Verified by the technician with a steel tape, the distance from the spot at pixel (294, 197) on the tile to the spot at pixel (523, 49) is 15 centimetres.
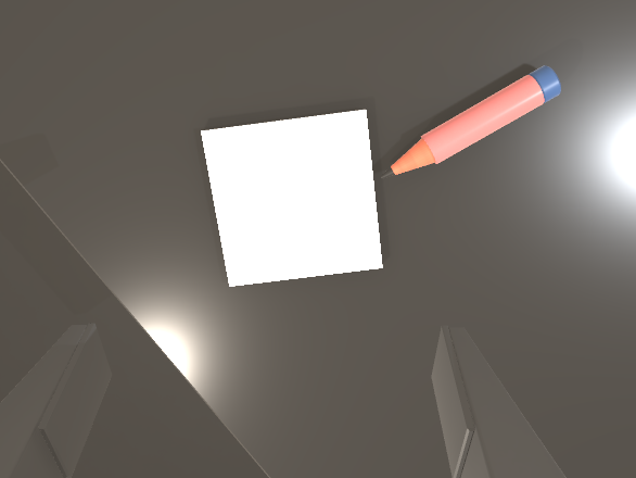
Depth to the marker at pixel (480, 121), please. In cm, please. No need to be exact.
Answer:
around 29 centimetres
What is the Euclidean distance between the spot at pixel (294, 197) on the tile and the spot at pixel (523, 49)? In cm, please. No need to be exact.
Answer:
15 centimetres
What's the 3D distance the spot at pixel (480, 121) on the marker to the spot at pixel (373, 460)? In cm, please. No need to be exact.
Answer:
around 23 centimetres
